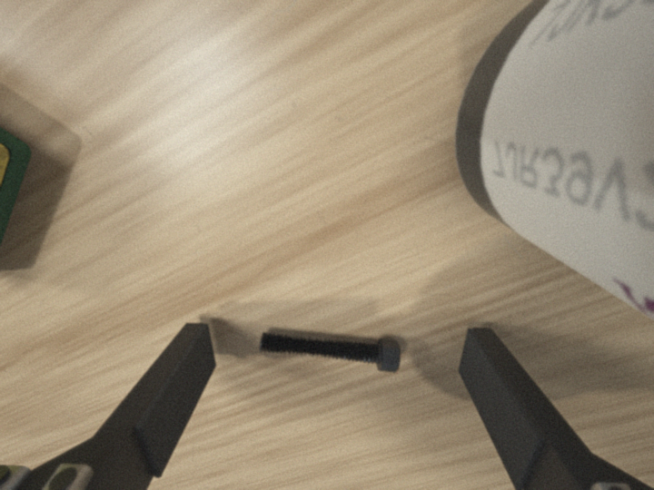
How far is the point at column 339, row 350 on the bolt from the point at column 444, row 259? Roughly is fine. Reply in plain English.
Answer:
As the crow flies, the point at column 339, row 350 on the bolt to the point at column 444, row 259 is 5 centimetres.
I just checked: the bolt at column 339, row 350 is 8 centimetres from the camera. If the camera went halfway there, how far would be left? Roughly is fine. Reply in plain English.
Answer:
That would be 4 centimetres.
